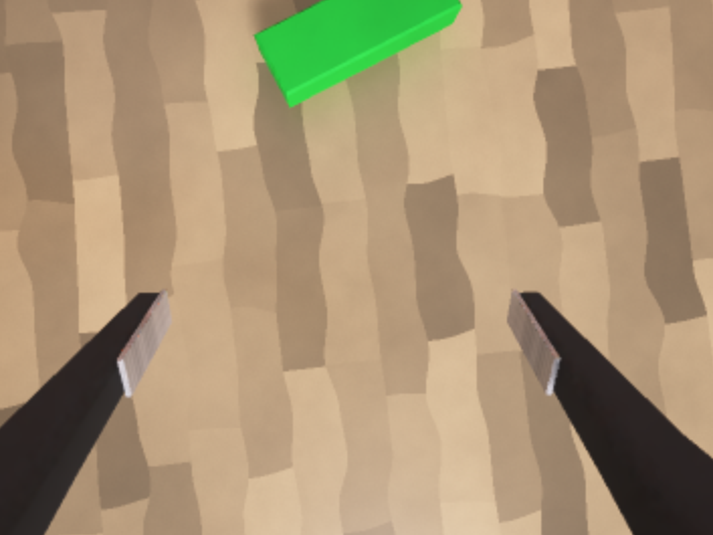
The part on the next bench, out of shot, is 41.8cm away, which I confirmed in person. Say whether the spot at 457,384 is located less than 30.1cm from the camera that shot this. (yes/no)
Yes
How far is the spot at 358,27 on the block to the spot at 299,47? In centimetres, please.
3cm
